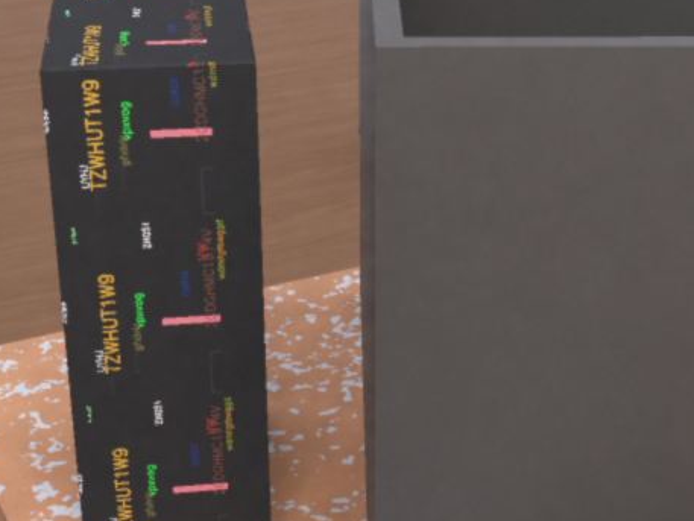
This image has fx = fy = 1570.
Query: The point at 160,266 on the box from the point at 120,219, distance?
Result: 2 cm
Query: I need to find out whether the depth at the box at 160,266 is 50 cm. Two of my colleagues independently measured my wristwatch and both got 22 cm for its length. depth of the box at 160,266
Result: 48 cm
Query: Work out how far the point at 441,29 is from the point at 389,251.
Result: 30 cm
